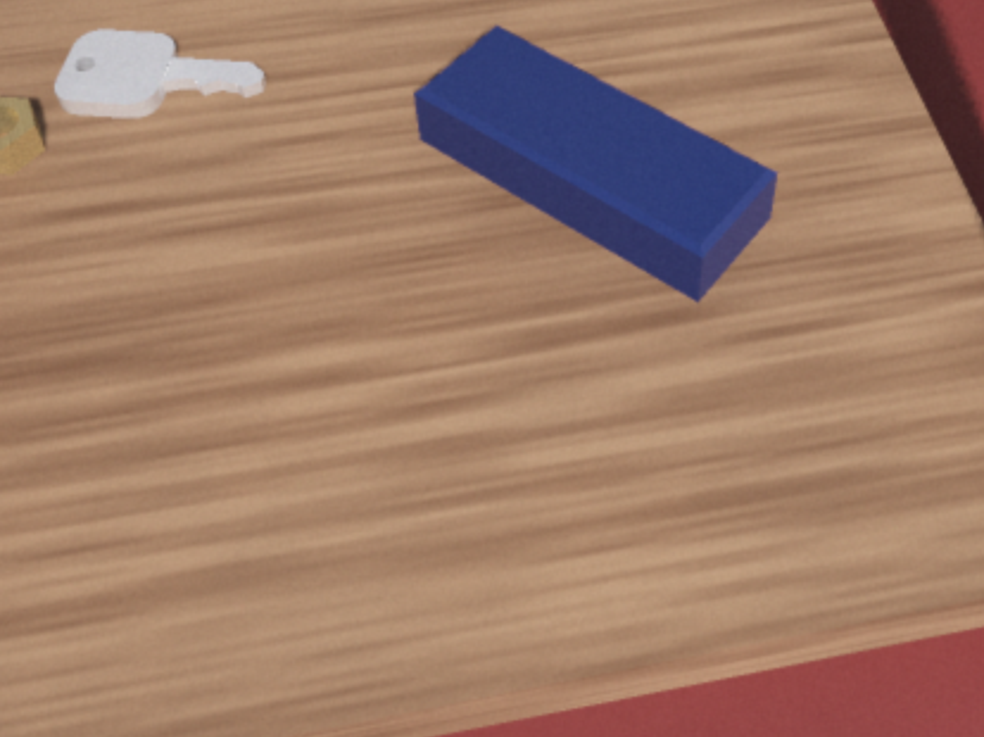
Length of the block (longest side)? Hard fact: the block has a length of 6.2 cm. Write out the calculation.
Physical size = 6.2 cm (as stated)
No estimate is needed, so the answer is 6.2 cm.
